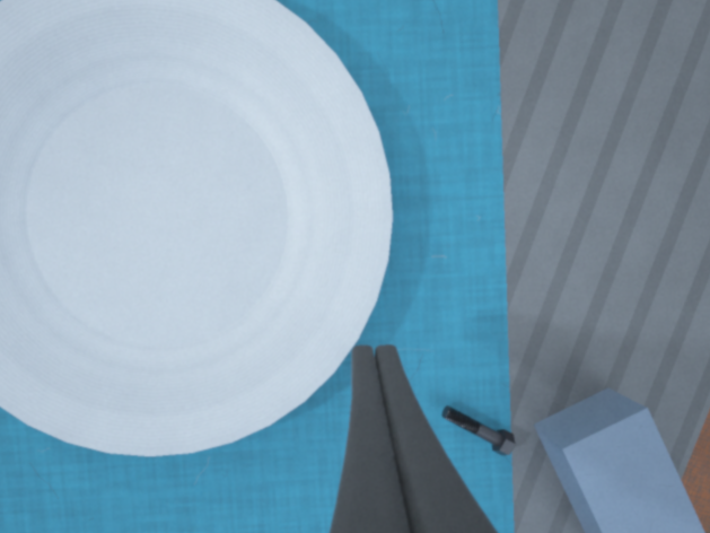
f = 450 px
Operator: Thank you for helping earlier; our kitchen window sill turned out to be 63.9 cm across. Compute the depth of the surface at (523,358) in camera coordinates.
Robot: Roughly 20.1 cm.
